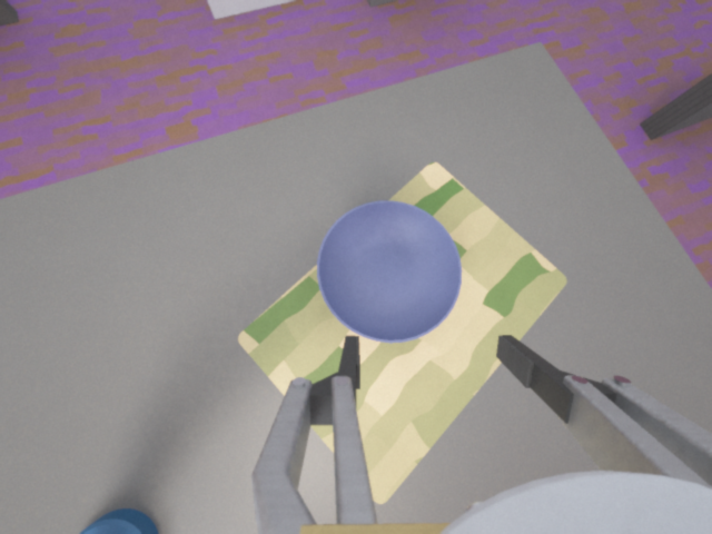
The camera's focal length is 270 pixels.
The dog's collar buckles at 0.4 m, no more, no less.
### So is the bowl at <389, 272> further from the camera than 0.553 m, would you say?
no

